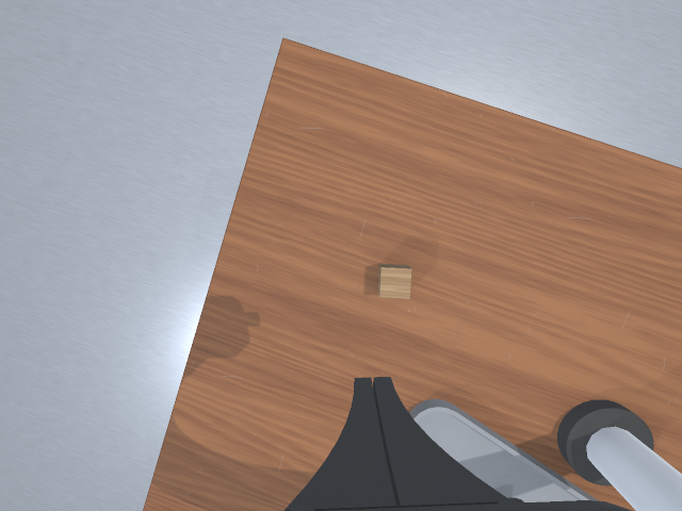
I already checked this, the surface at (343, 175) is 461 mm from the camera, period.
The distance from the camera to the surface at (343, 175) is 461 mm.
